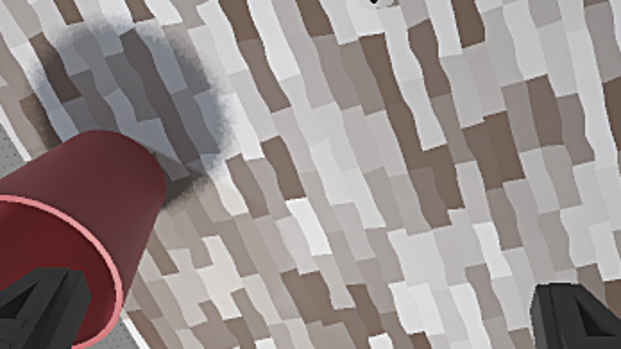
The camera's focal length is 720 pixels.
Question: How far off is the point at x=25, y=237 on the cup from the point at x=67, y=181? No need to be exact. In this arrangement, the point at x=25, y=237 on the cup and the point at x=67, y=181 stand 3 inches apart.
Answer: 3 inches

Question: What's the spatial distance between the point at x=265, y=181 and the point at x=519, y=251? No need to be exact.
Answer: 6 inches

